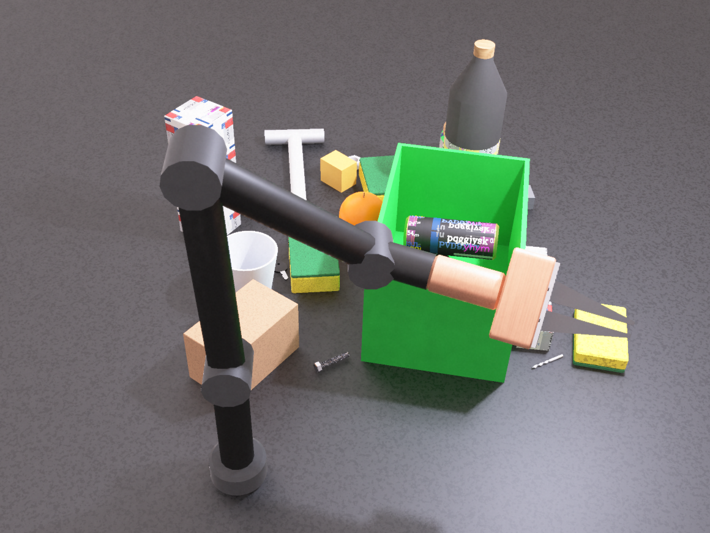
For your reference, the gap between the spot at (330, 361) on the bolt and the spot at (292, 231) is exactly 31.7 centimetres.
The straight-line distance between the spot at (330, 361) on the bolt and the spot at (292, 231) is 31.7 centimetres.
